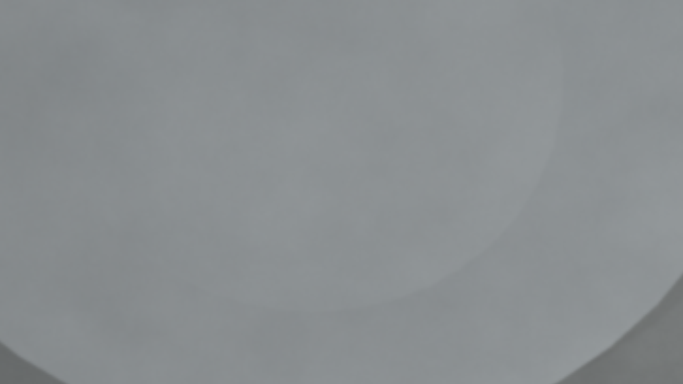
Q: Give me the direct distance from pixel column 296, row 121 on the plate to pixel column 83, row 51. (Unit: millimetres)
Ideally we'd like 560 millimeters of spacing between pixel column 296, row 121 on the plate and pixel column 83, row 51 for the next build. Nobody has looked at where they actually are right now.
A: Around 62 millimeters.
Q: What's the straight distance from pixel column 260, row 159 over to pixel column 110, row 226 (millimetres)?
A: Around 55 millimeters.
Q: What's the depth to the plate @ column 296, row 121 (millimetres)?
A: Around 226 millimeters.
